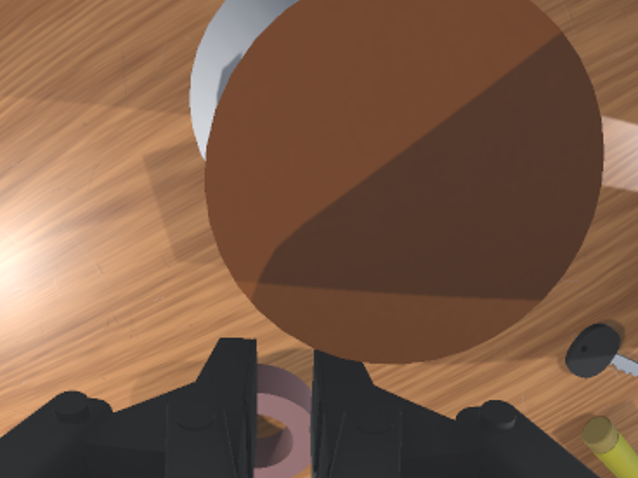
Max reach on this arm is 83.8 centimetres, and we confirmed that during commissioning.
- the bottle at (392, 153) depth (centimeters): 3.5
